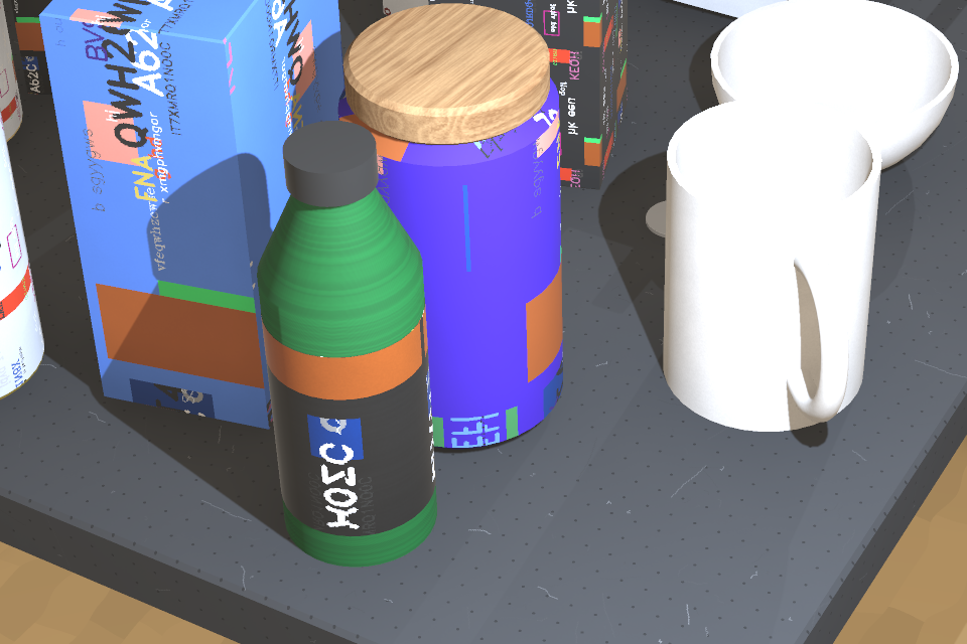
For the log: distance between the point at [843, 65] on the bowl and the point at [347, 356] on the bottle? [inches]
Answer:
The direct distance between the point at [843, 65] on the bowl and the point at [347, 356] on the bottle works out to 14.3 inches.
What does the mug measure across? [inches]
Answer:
The mug has a width of 2.9 inches.
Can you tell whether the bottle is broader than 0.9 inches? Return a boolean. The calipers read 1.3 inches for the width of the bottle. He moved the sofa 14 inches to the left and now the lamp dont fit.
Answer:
true
